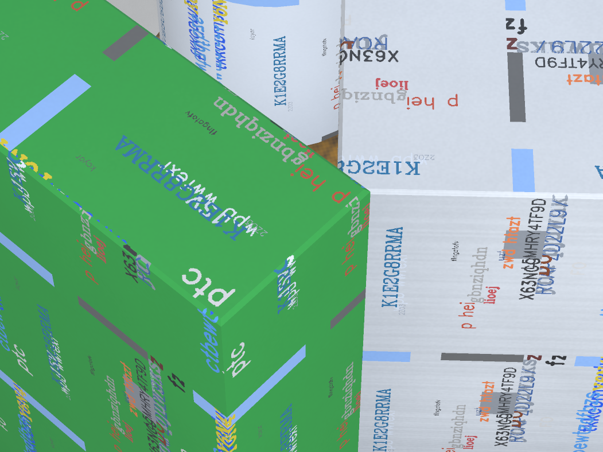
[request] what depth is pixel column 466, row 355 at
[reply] Roughly 0.43 m.
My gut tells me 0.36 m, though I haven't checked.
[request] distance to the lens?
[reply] Its depth is about 0.43 m.
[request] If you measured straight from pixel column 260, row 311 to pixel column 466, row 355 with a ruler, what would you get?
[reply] Approximately 0.12 m.
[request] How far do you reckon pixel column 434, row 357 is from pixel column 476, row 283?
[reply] Roughly 0.03 m.
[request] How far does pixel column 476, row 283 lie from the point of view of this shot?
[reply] Its depth is about 0.41 m.
